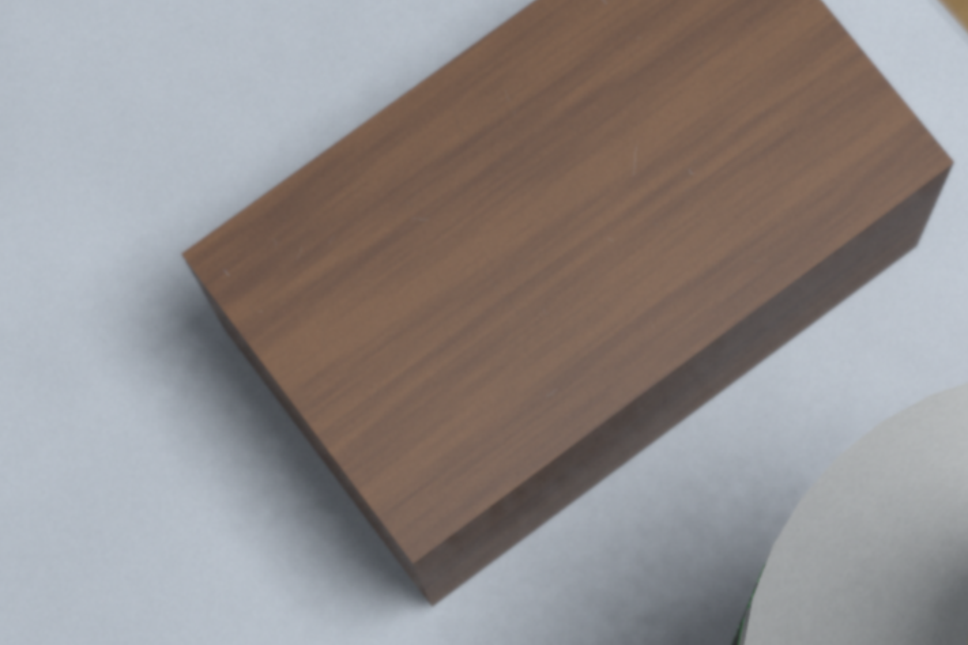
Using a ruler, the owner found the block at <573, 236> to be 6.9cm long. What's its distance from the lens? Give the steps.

True size ≈ 6.9 cm (your figure)
Edges: (303, 433), (845, 29)
Apparent size = √((845 − 303)² + (433 − 29)²) = 676 px
Focal length ≈ 2730 px
Distance from the camera = focal length × true size ÷ apparent size = 2730 × 6.9 ÷ 676 = 27.9 cm
